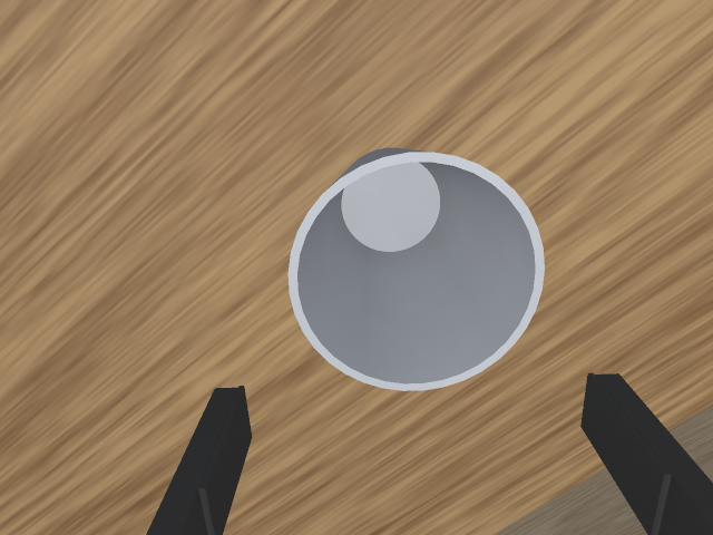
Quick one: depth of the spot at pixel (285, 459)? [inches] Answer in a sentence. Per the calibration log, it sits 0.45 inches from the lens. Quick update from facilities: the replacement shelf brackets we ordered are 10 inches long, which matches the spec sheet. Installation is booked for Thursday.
I think there's been a mix-up: it looks like 13 inches, not 0.45 inches.
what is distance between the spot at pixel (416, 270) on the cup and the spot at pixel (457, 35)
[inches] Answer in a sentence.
The distance is about 4.5 inches.
